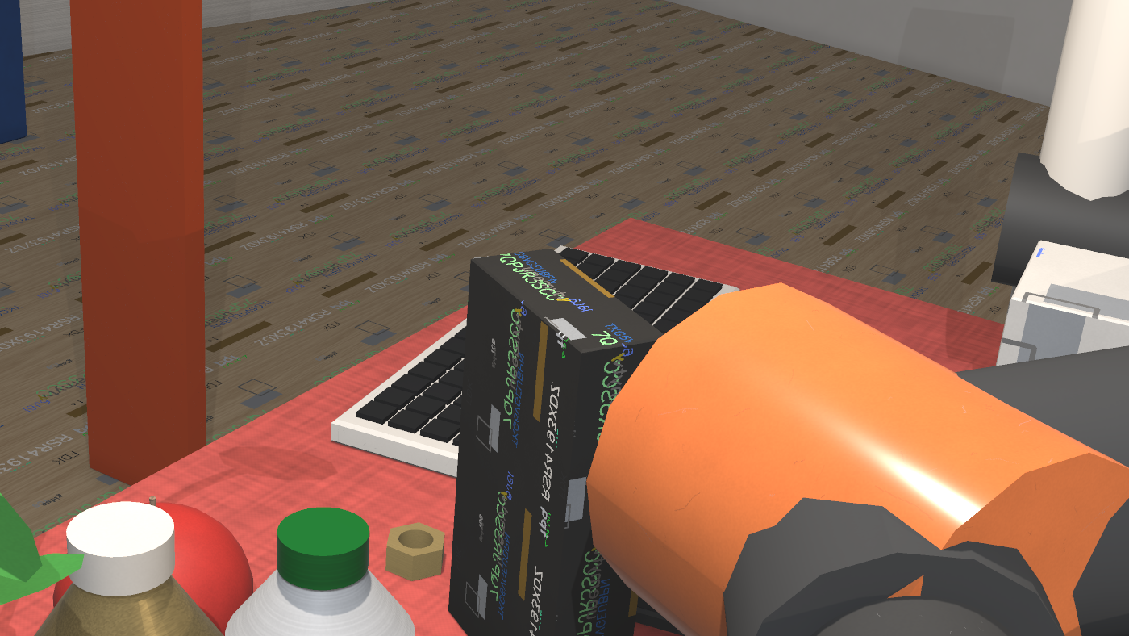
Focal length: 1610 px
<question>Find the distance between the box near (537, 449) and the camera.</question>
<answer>about 620mm</answer>
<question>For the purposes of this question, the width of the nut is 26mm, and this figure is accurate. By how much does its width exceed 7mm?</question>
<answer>19mm</answer>
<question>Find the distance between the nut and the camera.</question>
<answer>about 732mm</answer>
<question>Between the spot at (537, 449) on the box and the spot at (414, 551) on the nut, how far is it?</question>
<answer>about 142mm</answer>
